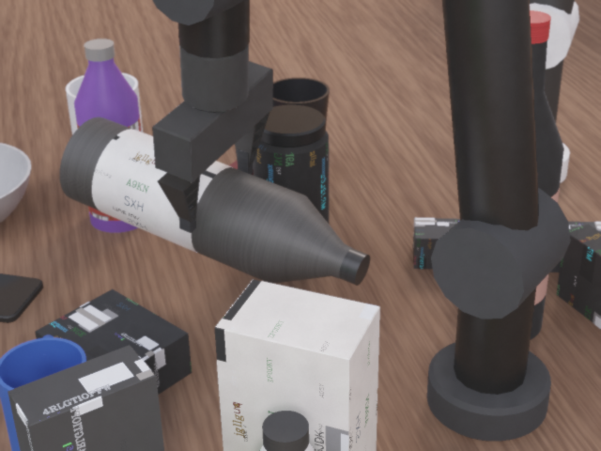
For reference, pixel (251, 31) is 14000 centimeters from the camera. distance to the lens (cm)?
About 166.5 centimeters, going by the photo. Is 14000 centimeters a typo?
